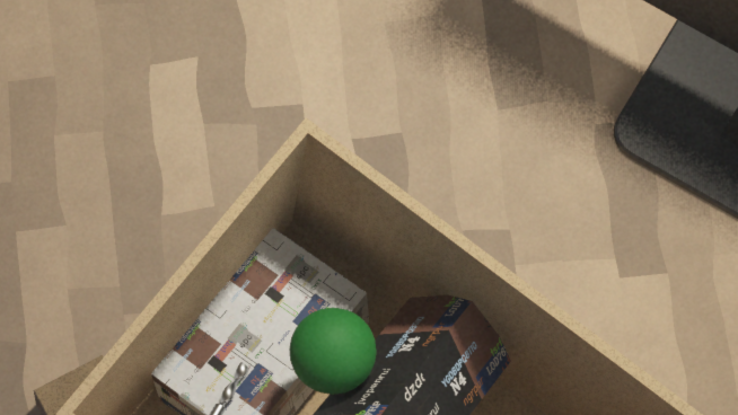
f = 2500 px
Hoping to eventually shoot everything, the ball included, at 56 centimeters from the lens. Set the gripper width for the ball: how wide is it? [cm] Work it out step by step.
Distance from the camera ≈ 190.4 cm
Edge pixels: (302, 320), (363, 380)
Size in the image = sqrt((363 - 302)^2 + (380 - 320)^2) = 86 px
Physical size = distance from the camera * size in the image / focal length = 190.4 * 86 / 2500 = 6.5 cm
